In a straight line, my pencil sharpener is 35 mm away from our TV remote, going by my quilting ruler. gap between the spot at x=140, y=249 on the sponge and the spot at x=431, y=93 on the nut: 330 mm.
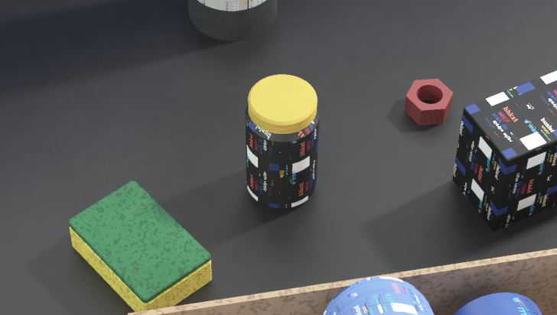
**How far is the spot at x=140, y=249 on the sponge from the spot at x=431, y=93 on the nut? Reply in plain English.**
330 mm

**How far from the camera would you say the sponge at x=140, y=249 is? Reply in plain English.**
1156 mm from the camera.

